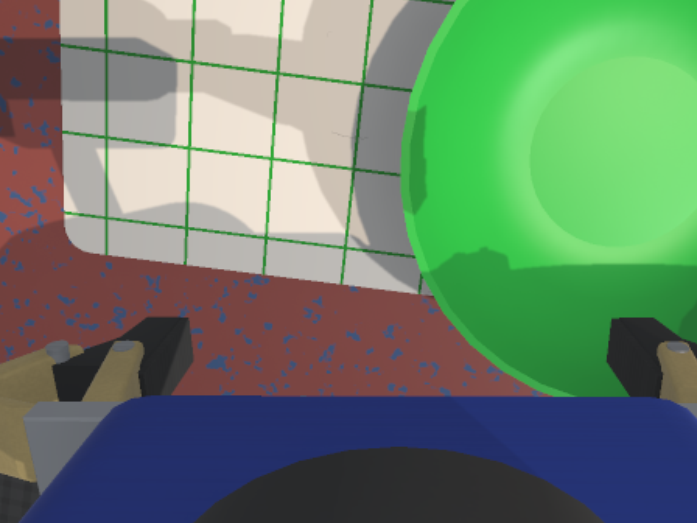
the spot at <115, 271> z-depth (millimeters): 273
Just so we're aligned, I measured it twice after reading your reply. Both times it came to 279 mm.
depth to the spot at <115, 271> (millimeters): 279
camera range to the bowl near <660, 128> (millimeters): 233
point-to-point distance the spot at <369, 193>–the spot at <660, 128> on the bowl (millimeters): 124
